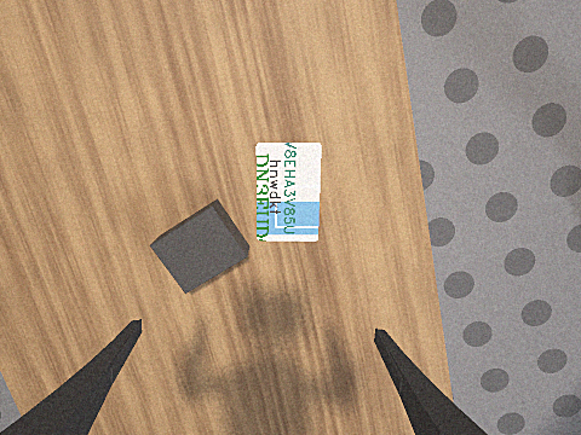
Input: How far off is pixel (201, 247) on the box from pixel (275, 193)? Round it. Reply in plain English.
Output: The distance is about 3 in.
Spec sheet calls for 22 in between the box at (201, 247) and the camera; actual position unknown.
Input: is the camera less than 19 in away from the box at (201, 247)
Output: yes
